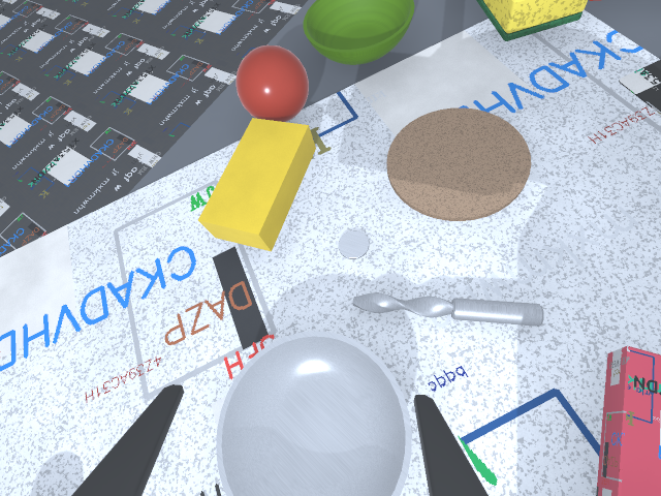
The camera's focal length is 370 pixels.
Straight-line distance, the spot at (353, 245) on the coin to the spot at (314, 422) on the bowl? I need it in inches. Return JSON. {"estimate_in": 4.3}
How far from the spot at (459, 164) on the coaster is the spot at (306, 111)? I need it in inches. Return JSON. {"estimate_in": 5.4}
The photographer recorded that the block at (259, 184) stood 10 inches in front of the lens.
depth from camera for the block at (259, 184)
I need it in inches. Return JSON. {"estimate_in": 10}
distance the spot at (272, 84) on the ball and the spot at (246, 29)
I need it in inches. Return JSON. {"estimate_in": 53.2}
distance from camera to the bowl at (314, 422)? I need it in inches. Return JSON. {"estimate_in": 7.9}
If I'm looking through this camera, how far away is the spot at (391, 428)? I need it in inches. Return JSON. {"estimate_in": 7.3}
